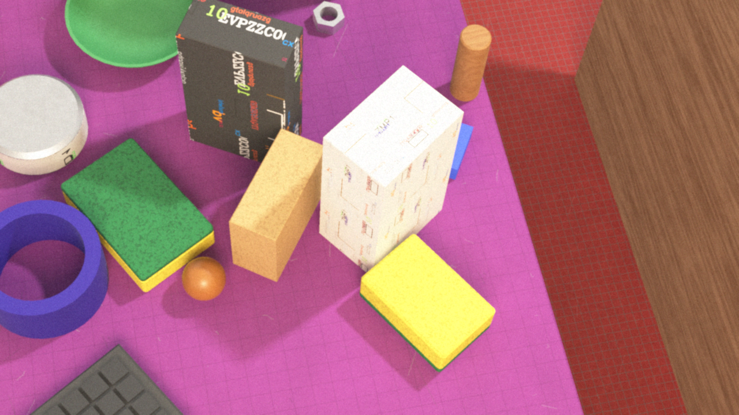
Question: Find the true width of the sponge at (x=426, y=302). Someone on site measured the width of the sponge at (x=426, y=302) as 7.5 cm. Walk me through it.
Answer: Actual span ≈ 7.5 cm (as stated)
So the width is 7.5 cm.
